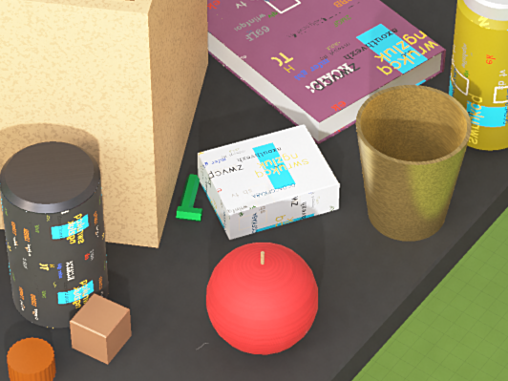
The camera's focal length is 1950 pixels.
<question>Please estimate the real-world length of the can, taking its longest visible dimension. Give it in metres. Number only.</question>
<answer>0.13</answer>
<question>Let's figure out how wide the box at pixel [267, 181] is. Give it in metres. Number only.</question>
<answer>0.09</answer>
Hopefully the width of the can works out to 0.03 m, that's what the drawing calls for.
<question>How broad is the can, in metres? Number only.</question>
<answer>0.06</answer>
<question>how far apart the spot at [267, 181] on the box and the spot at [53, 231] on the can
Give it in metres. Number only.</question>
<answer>0.2</answer>
